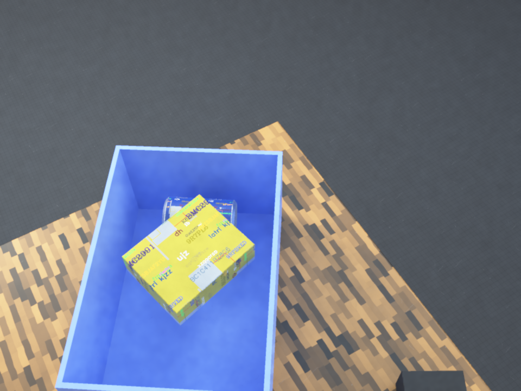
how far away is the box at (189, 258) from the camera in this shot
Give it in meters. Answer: The camera is 0.854 metres from the box at (189, 258).
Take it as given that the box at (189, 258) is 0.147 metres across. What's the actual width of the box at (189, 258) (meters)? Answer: From what you told me, 0.147 metres.
